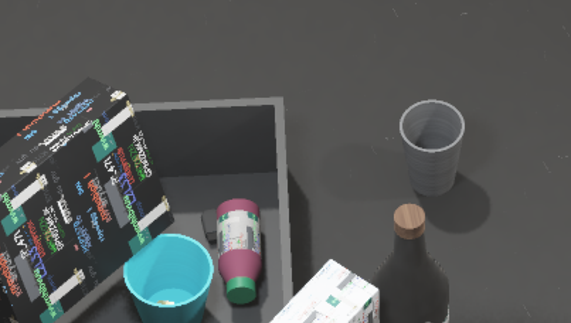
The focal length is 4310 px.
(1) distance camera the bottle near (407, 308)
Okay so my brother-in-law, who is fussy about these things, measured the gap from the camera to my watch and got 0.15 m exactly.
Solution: Approx. 4.2 m.
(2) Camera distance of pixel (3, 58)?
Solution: Approx. 4.64 m.
